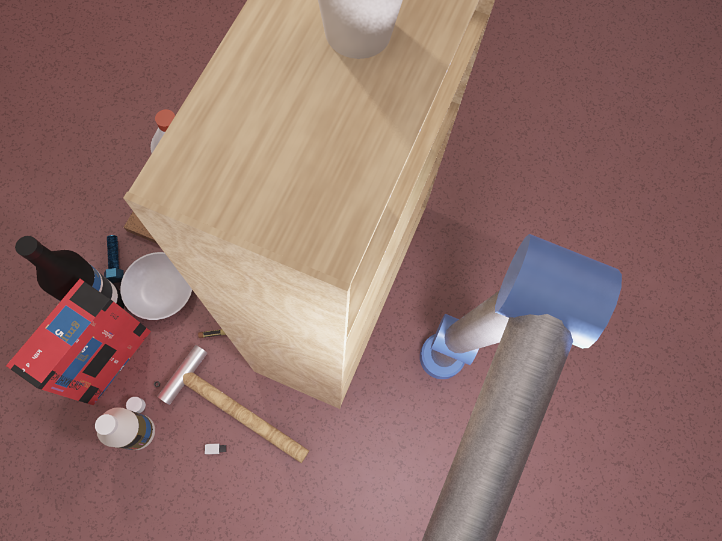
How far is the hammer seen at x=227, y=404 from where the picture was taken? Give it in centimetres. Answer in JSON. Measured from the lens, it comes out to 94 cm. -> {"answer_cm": 94}
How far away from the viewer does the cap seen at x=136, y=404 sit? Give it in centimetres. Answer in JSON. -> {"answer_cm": 93.8}
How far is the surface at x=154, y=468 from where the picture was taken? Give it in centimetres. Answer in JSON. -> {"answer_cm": 92.6}
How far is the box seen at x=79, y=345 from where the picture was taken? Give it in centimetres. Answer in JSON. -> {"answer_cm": 81.1}
